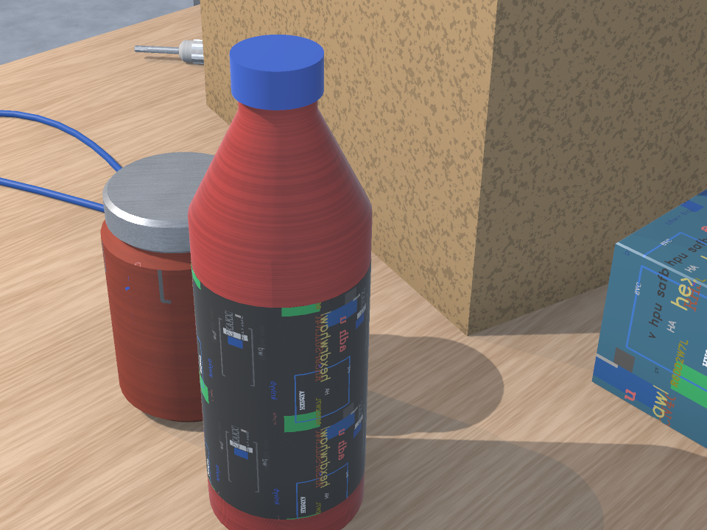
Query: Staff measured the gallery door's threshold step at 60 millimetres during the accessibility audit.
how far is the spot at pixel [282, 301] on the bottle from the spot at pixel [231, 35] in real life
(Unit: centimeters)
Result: From the spot at pixel [282, 301] on the bottle to the spot at pixel [231, 35] it is 36.2 centimetres.
